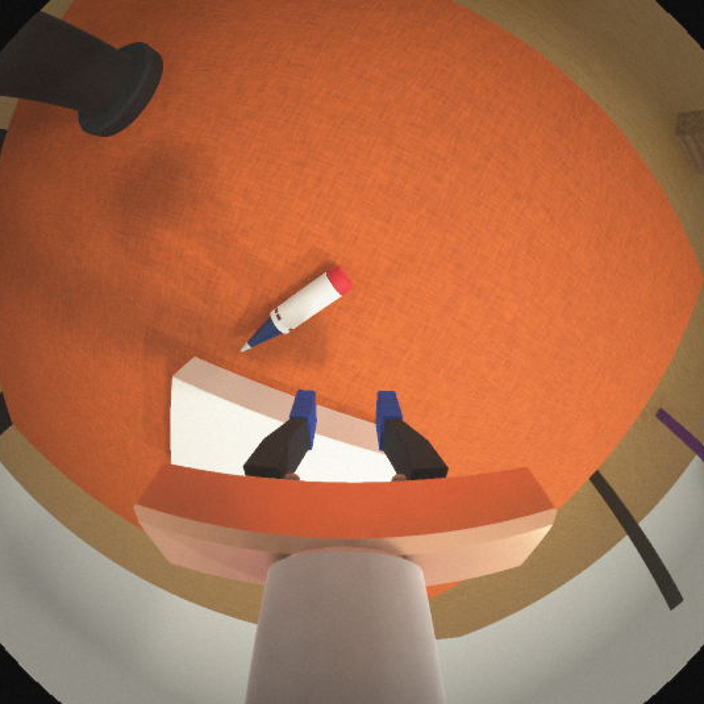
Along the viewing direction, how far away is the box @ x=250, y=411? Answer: 18.2 cm
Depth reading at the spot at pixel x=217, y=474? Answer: 7.7 cm
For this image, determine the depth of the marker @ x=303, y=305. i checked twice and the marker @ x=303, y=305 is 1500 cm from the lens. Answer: I think there's been a mix-up: it looks like 17.2 cm, not 1500 cm.
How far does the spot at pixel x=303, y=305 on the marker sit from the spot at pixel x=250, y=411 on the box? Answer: 7.9 cm
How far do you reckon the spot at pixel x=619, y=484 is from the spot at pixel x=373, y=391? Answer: 254.8 cm
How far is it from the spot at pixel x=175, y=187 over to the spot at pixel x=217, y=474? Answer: 19.4 cm
